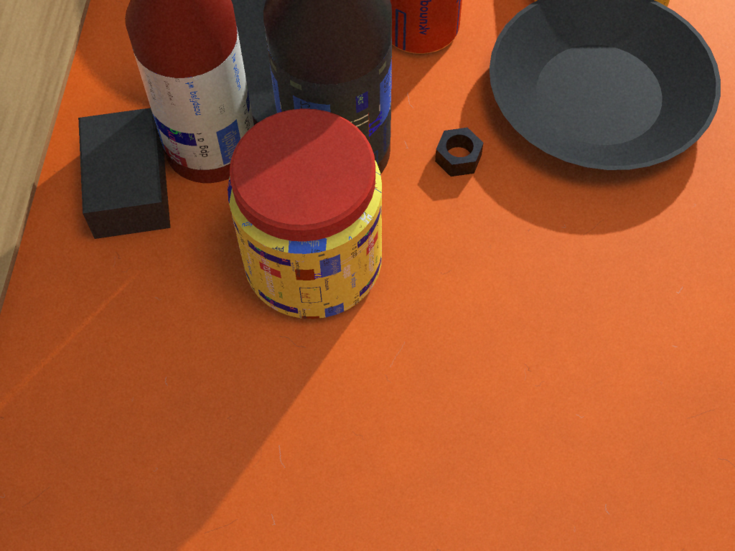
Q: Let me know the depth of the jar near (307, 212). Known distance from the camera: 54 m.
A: I think there's been a mix-up: it looks like 54 centimetres, not 54 m.
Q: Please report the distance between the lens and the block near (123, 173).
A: 63.5 centimetres
